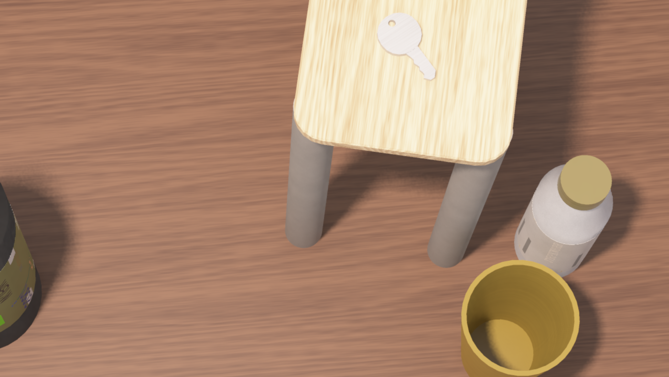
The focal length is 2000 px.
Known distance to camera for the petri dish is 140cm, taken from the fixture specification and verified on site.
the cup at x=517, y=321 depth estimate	127.8cm
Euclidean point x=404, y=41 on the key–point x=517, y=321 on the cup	27.8cm
